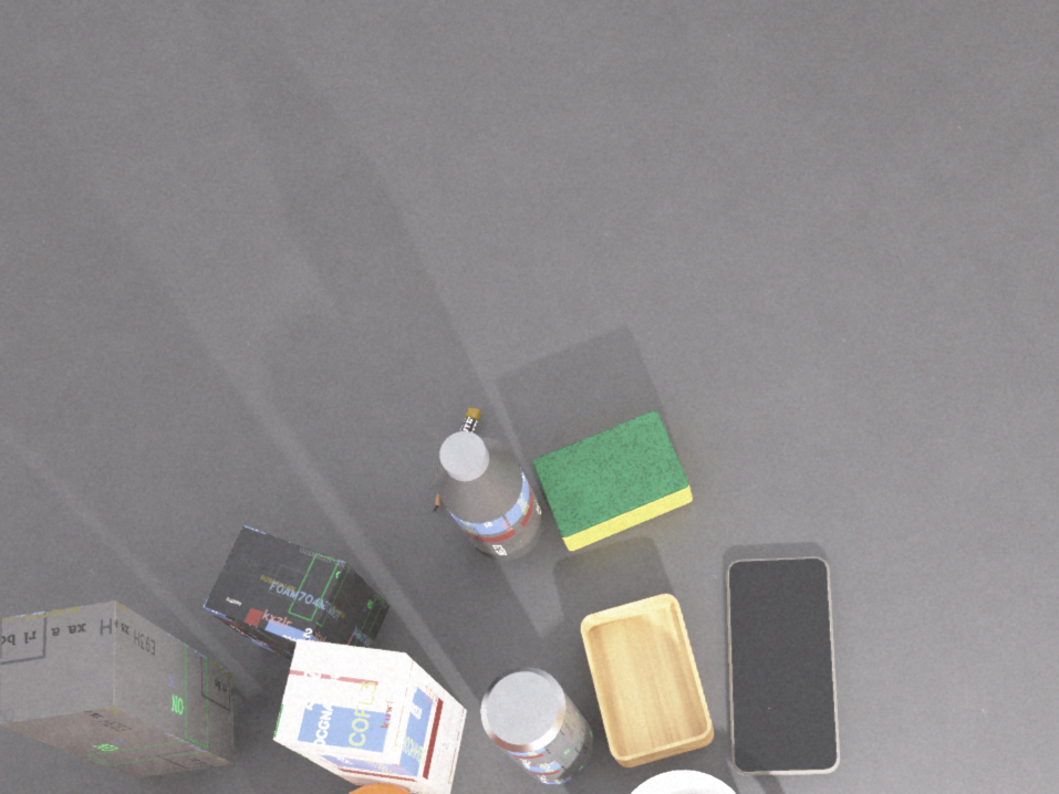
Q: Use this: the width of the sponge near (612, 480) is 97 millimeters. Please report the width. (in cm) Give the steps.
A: True size = 9.7 cm (given)
There's nothing to calculate: the width is 9.7 cm.
